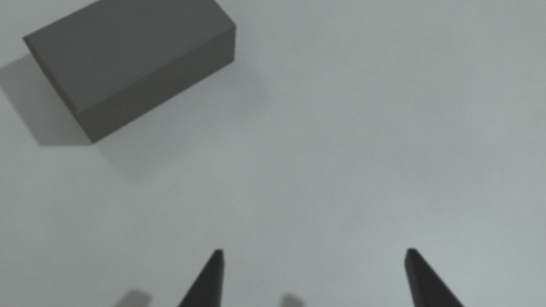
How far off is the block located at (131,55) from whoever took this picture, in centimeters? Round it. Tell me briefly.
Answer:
The z-distance from the camera to the block located at (131,55) is 17 cm.
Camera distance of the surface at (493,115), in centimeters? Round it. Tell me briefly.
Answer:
The depth of the surface at (493,115) is 21 cm.
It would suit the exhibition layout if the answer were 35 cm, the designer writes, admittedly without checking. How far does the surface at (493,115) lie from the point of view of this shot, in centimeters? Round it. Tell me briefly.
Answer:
Along the camera's viewing axis, the surface at (493,115) is 21 cm out.
